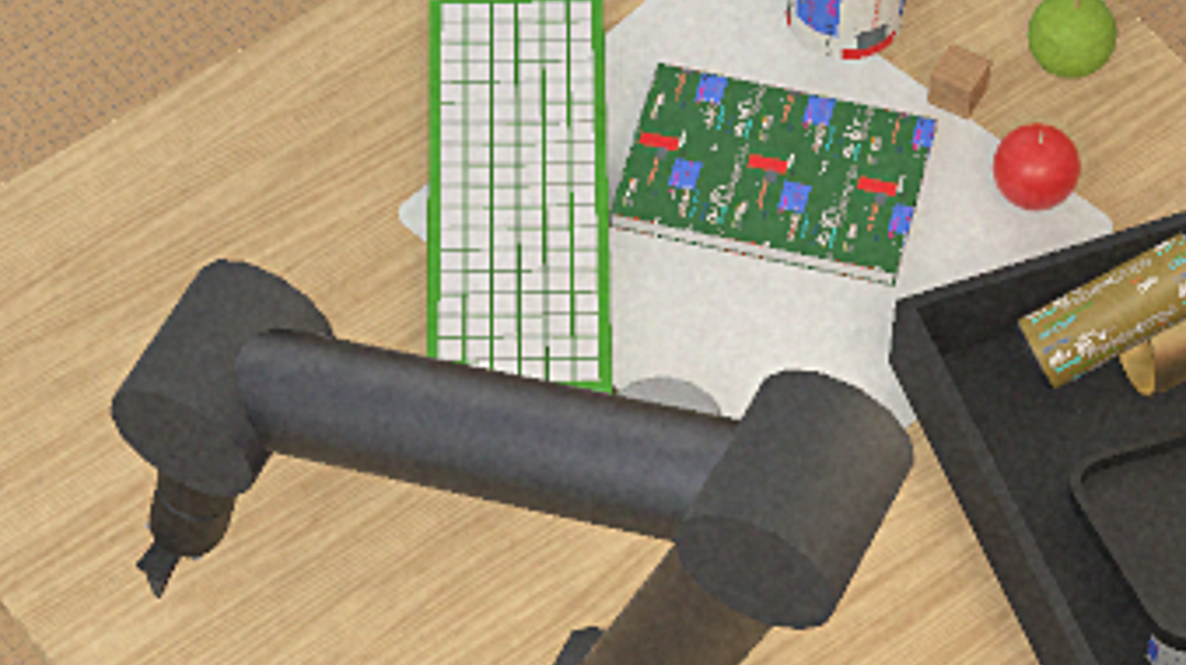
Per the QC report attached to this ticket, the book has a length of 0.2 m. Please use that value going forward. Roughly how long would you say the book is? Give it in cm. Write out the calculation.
Real size = 20.0 cm (your figure)
There's nothing to calculate: the length is 20.0 cm.
